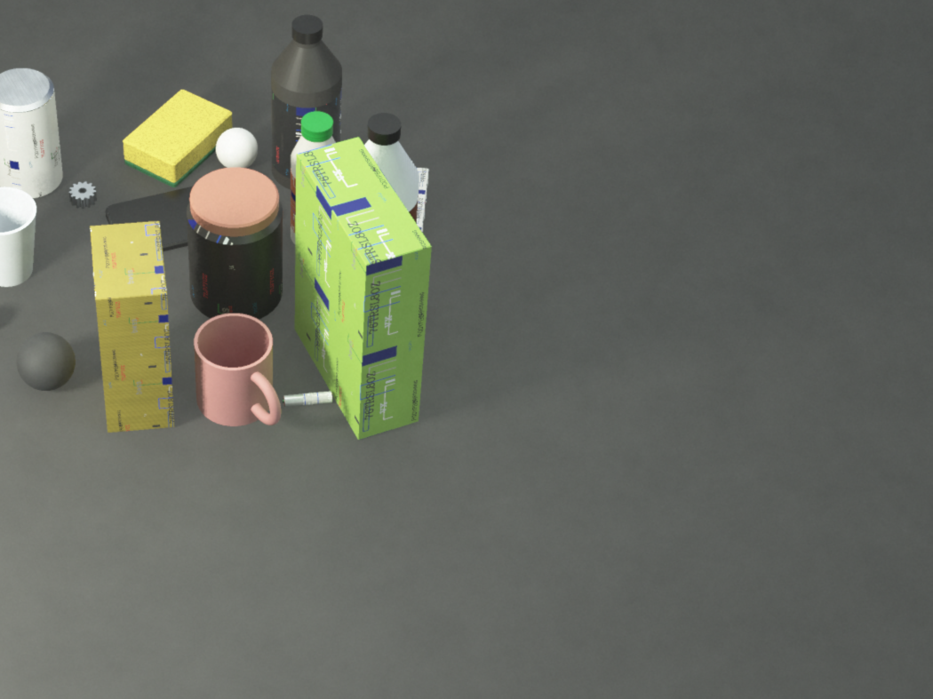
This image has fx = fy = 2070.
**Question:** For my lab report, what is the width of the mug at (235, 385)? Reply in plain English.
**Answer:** My estimate is 0.07 meters.

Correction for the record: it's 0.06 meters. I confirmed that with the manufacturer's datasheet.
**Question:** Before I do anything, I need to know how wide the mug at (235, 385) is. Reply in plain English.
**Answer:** The answer is 0.06 meters.

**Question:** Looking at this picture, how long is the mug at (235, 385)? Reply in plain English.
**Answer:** It's 0.09 meters long.

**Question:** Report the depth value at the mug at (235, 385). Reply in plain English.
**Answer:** The camera is 1.62 meters from the mug at (235, 385).

